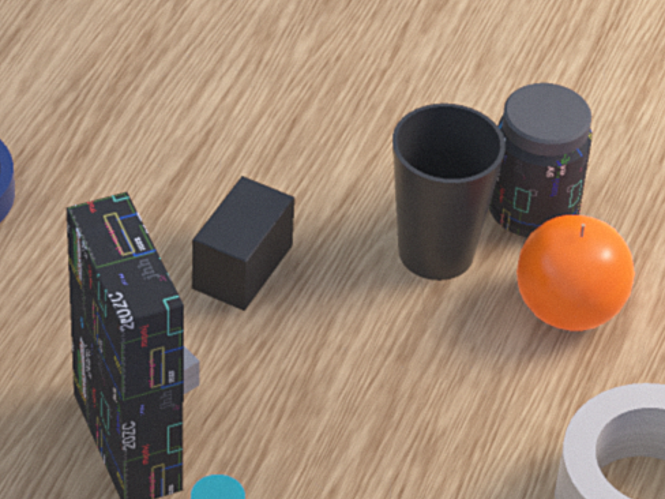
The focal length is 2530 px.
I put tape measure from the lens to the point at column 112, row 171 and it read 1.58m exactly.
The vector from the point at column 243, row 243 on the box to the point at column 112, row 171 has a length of 0.14m.
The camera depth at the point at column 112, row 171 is 1.58m.
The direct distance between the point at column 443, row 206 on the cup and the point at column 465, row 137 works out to 0.06m.
